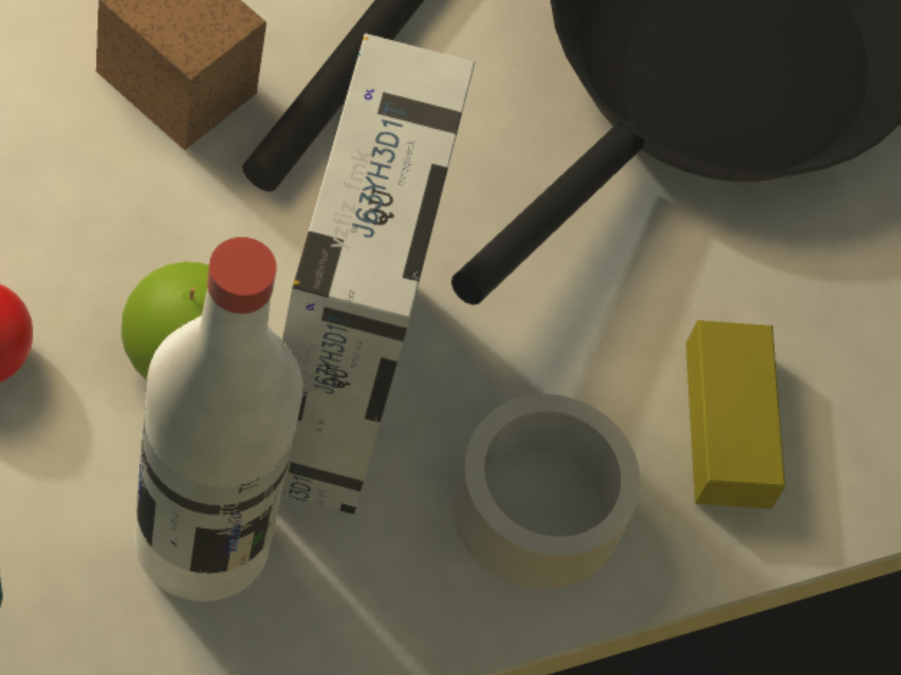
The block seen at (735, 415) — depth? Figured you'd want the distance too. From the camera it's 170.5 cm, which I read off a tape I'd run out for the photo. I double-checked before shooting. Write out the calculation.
Depth ≈ 170.5 cm (from the question)
There's nothing to calculate: the depth is 170.5 cm.
